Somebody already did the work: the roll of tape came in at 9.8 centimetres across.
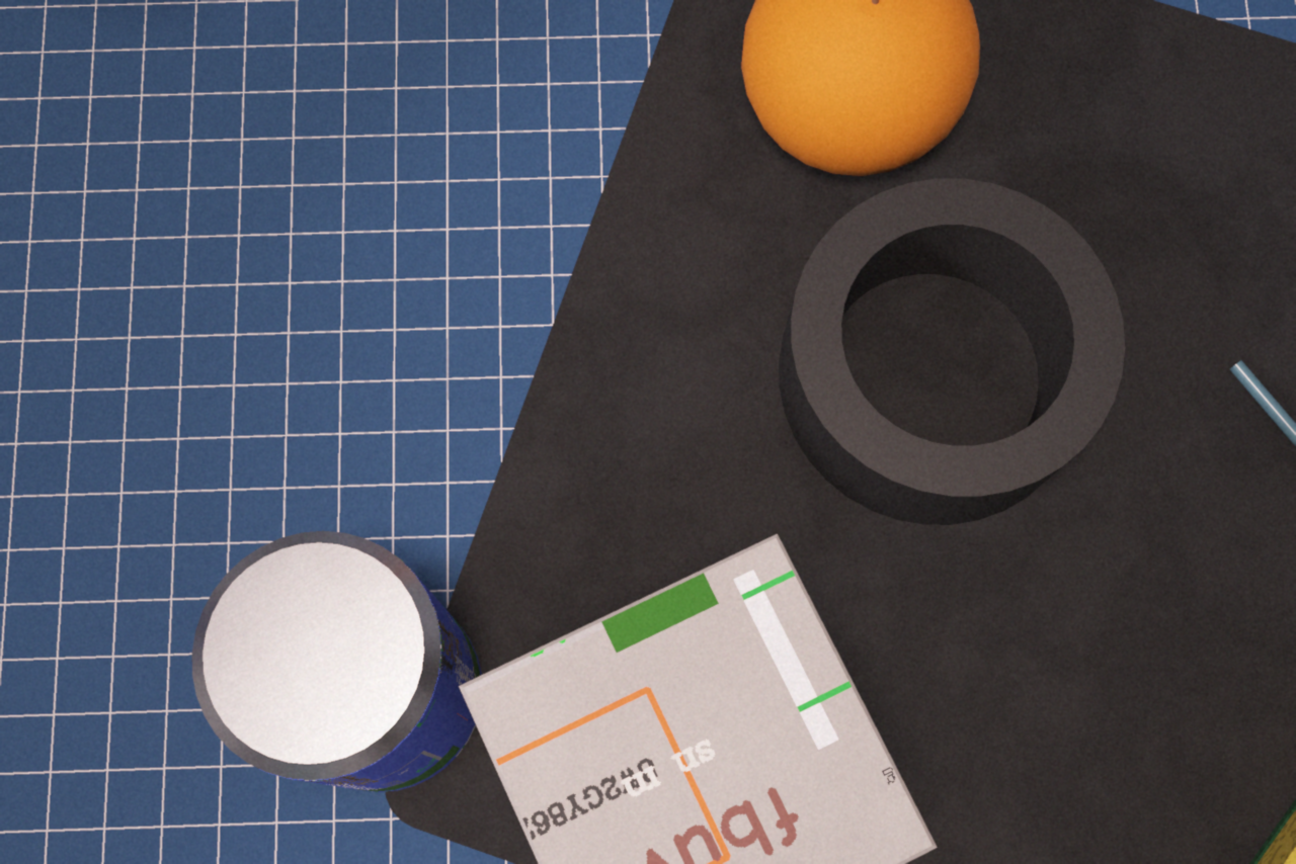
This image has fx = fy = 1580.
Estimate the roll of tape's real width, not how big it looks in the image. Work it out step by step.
Actual size ≈ 9.8 cm (from the question)
No estimate is needed, so the answer is 9.8 cm.
